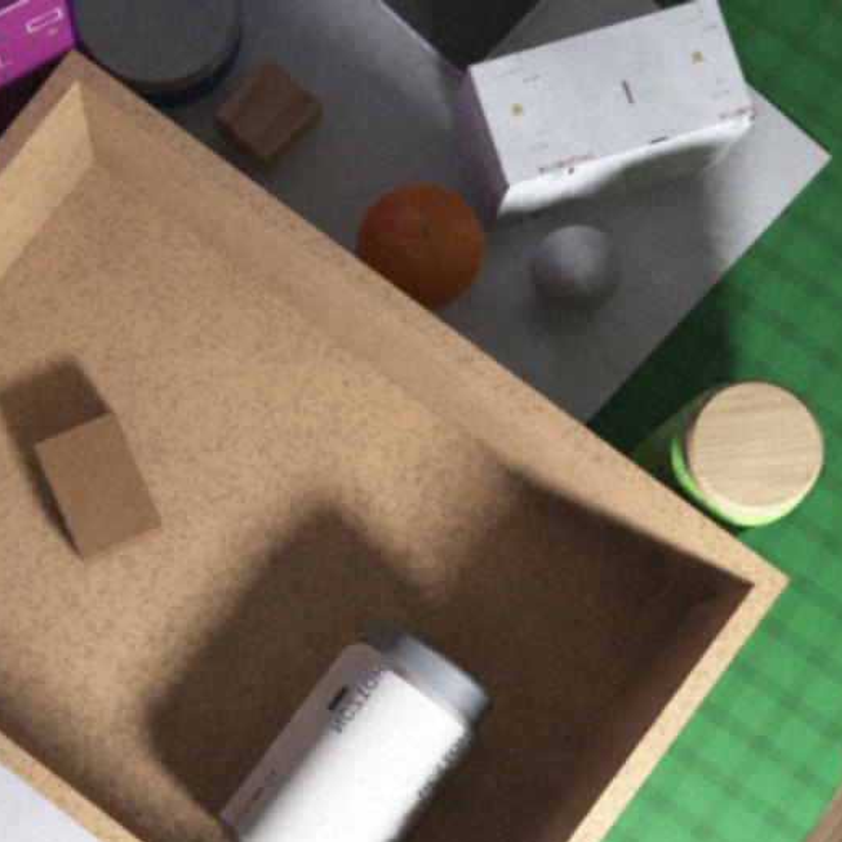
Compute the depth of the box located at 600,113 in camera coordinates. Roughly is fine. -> Roughly 0.92 m.
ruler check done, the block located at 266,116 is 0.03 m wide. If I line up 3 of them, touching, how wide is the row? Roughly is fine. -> 0.09 m.
